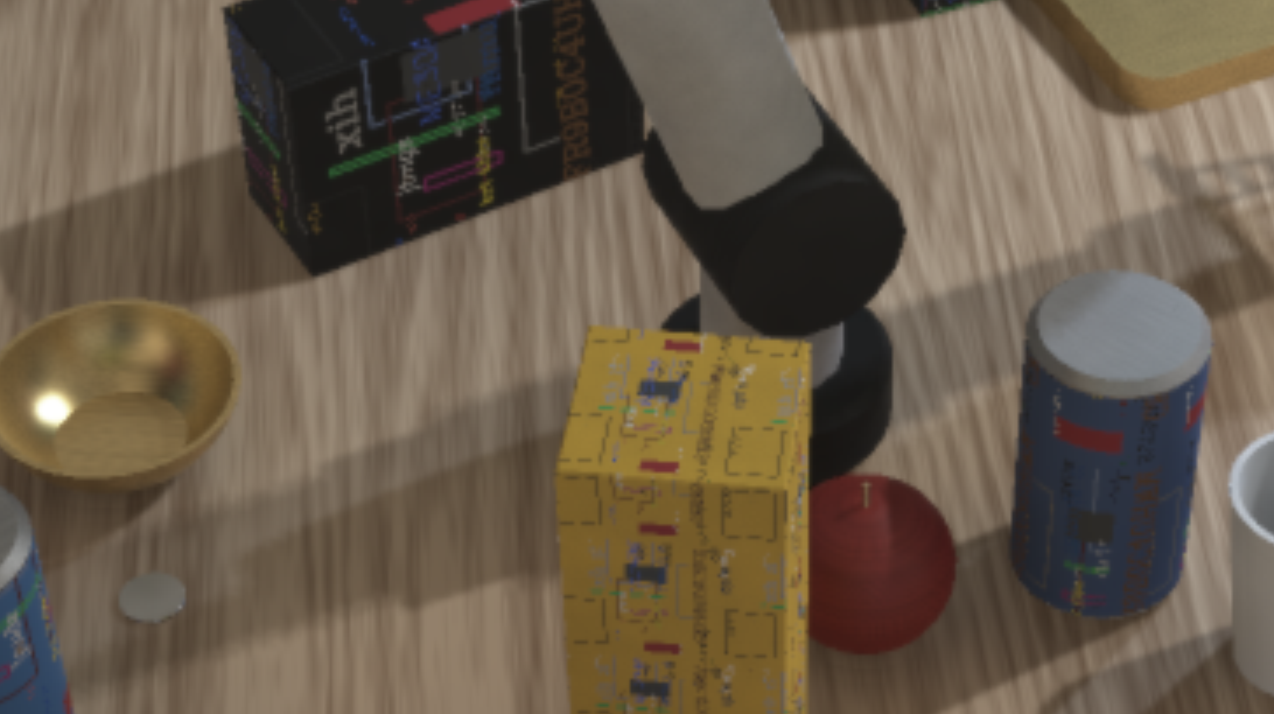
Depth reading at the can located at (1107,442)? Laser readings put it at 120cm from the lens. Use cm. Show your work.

Depth ≈ 120.0 cm (given)
Answer: 120.0 cm
